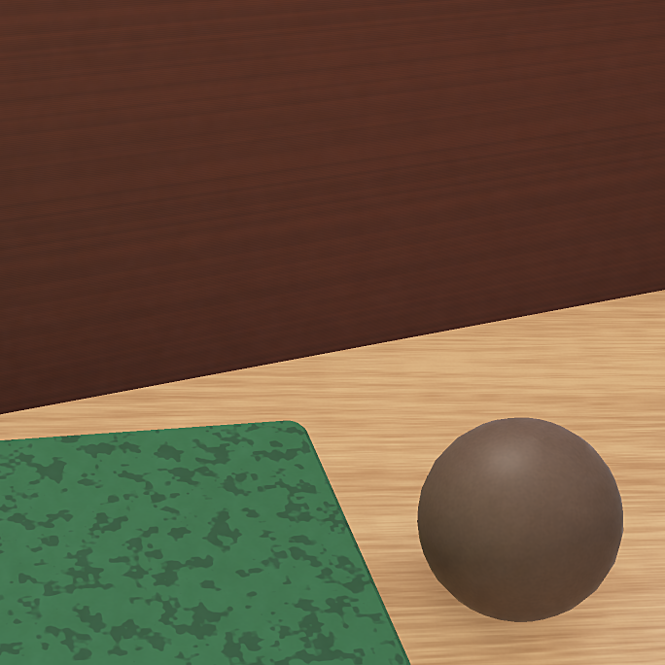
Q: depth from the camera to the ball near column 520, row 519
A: 27.8 centimeters
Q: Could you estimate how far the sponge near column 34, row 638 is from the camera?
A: 24.2 centimeters
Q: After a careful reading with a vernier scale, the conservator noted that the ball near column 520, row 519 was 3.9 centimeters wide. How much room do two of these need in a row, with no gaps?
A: 7.8 centimeters
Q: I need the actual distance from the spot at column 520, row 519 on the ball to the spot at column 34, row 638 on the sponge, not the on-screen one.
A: 9.3 centimeters
